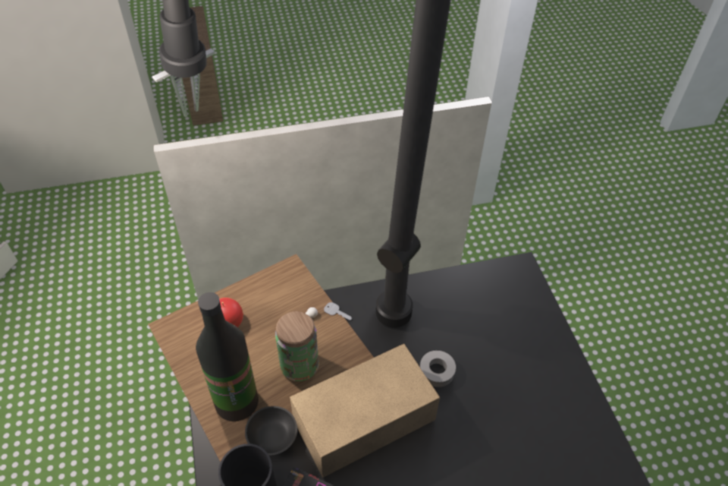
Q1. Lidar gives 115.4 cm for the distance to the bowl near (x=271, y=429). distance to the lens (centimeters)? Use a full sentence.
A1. The depth of the bowl near (x=271, y=429) is 115.4 cm.

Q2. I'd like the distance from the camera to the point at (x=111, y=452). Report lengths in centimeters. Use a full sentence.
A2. Seen from the camera, the point at (x=111, y=452) lies at a depth of 193.4 cm.

